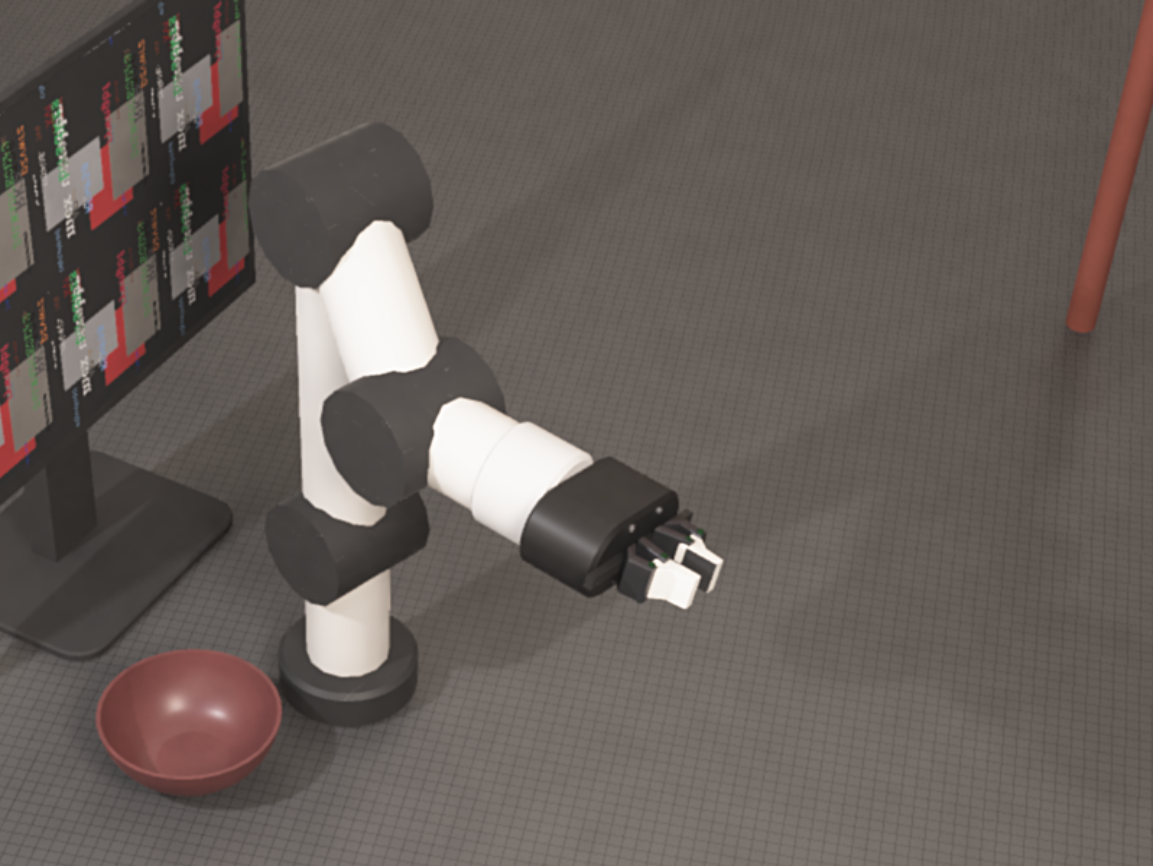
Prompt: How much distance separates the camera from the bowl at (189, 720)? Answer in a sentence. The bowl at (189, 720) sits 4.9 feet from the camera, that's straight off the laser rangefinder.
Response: The camera is 4.9 feet from the bowl at (189, 720).

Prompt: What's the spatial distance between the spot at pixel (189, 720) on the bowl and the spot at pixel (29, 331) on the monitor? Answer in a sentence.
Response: I get 0.9 feet.

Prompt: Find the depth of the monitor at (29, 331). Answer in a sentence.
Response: It's 4.8 feet away.

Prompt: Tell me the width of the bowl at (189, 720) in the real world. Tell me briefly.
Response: 0.4 feet wide.

